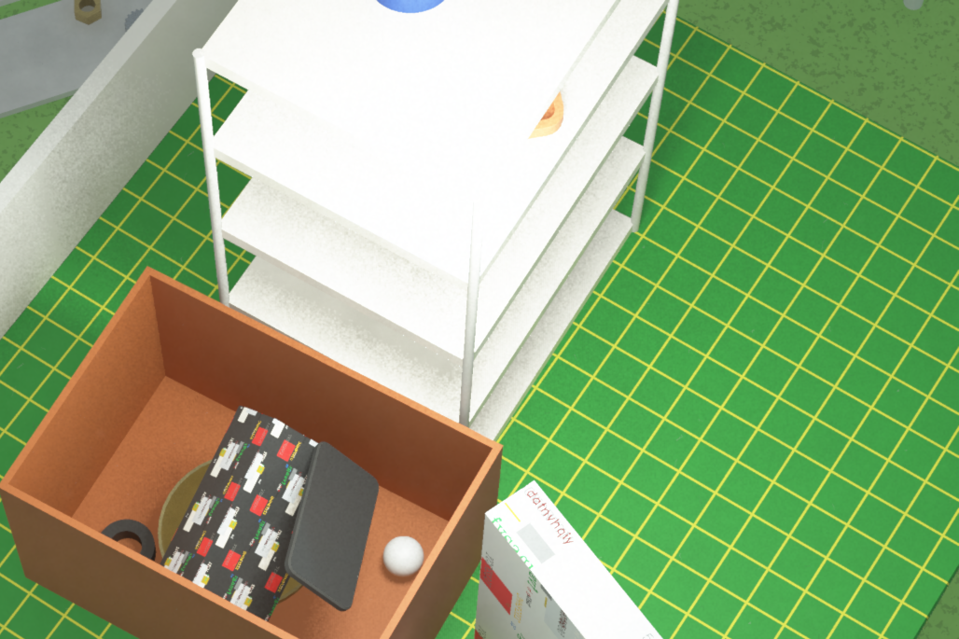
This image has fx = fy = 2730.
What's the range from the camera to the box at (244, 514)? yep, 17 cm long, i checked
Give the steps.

Real span = 17.0 cm (as stated)
Edge pixels: (213, 592), (295, 430)
Span in pixels = √((295 − 213)² + (592 − 430)²) = 182 px
Depth = focal length × real span / span in pixels = 2730 × 17.0 / 182 = 255.0 cm
